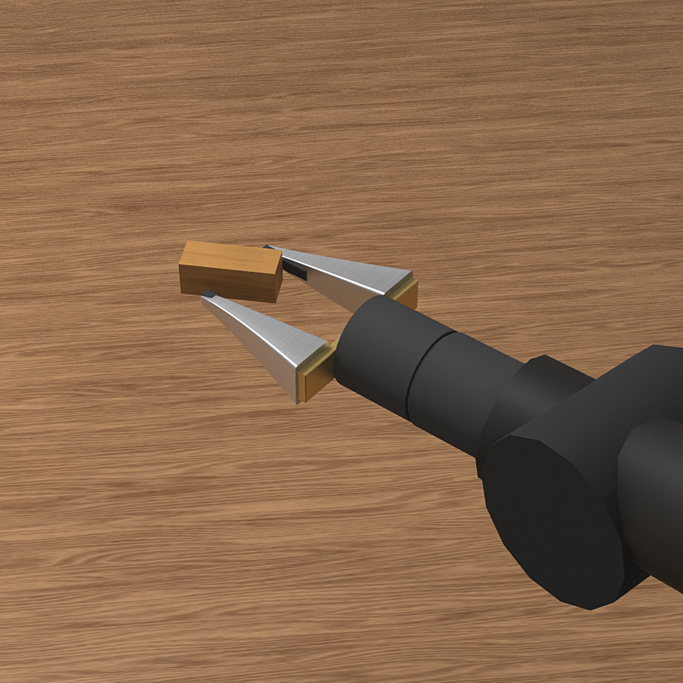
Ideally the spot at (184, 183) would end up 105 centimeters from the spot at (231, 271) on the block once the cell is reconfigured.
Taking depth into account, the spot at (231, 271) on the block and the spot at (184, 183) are 181 centimeters apart.
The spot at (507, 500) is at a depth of 91 centimeters.
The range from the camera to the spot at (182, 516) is 218 centimeters.
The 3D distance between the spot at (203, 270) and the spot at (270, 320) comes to 7 centimeters.
